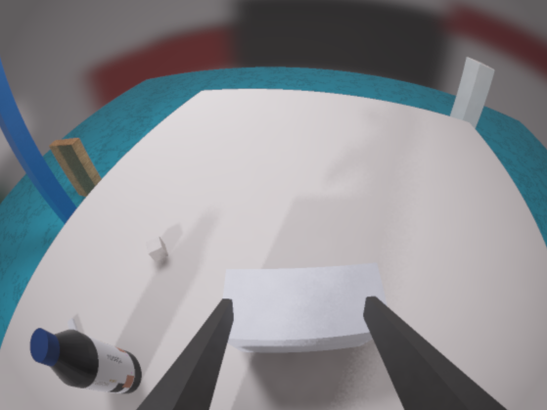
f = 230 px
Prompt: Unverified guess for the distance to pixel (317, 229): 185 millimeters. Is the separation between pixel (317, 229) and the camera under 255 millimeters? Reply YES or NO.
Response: NO

